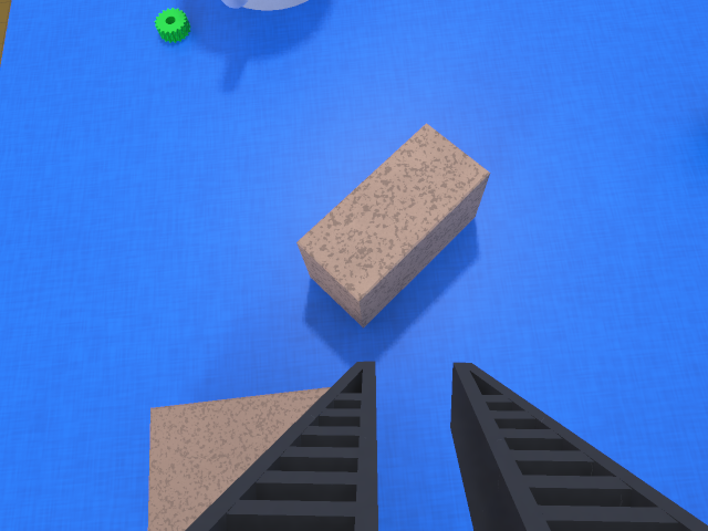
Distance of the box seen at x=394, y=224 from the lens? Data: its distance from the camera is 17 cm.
17 cm
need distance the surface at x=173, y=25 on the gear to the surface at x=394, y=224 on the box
Roughly 14.3 cm
